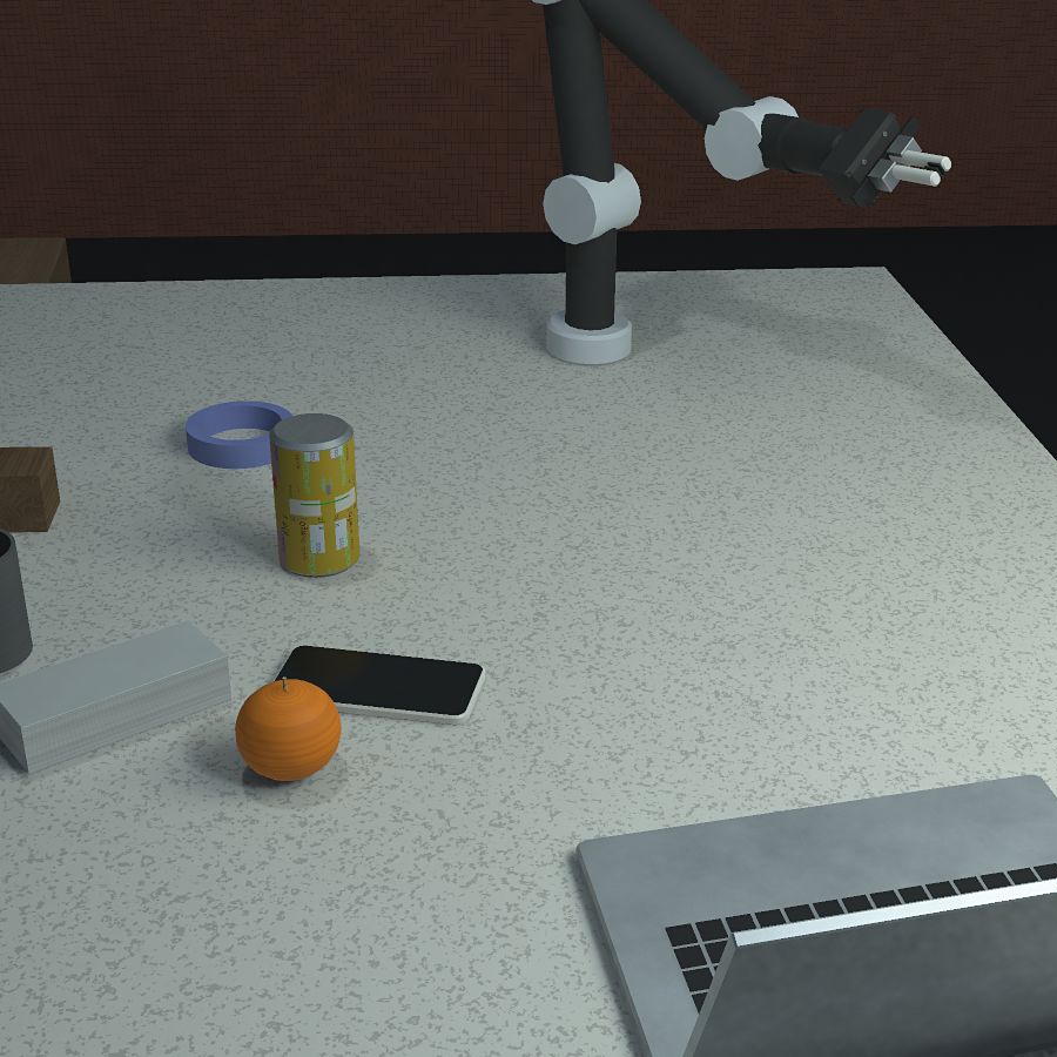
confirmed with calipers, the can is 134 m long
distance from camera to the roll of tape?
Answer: 1574mm
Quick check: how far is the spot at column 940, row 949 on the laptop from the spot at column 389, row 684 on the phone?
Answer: 558mm
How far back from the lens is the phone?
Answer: 1202mm
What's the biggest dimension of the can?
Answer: Roughly 134mm. The 134 m figure must have the wrong number or unit.
